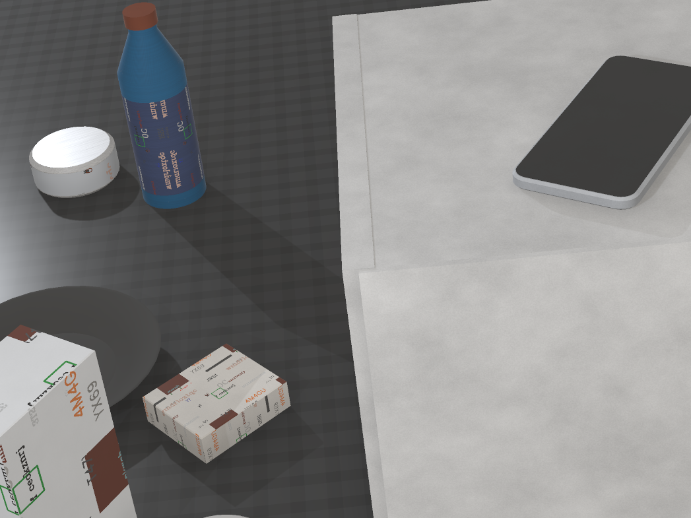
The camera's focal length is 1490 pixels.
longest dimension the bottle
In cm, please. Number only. 19.9
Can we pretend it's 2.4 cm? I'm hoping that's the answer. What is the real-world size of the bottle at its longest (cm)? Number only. 19.9
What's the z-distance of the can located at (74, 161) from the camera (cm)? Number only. 143.1
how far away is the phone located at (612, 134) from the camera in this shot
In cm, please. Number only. 84.9
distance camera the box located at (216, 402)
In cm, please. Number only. 112.5
